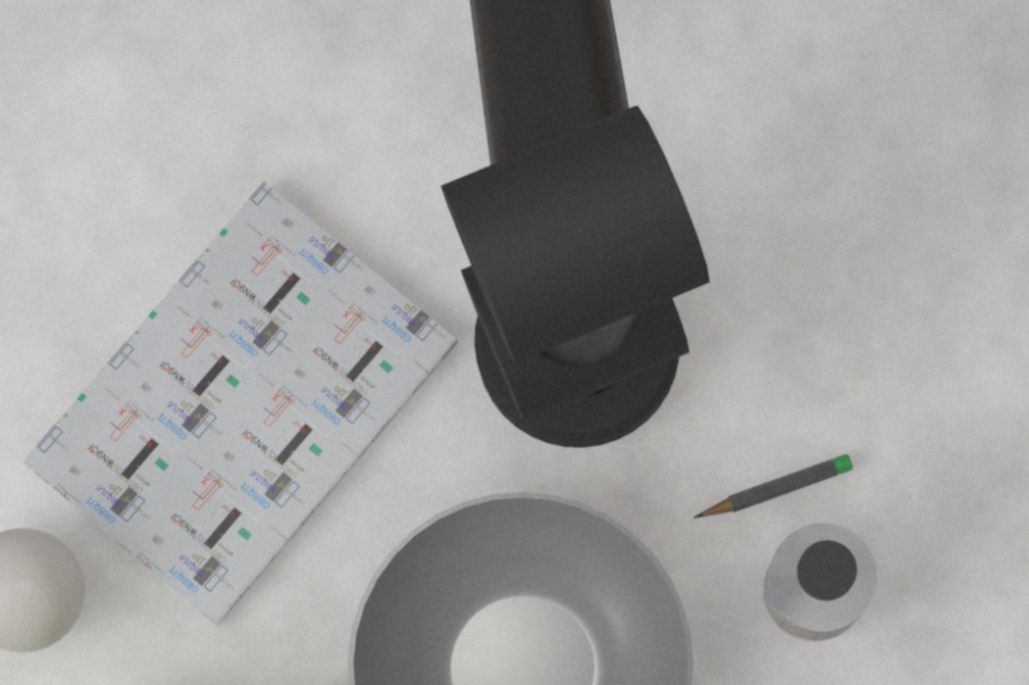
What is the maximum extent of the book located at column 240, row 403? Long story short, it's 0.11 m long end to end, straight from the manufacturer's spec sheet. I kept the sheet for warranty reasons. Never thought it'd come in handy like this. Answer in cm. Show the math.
True size = 11.0 cm, as given
So the length is 11.0 cm.
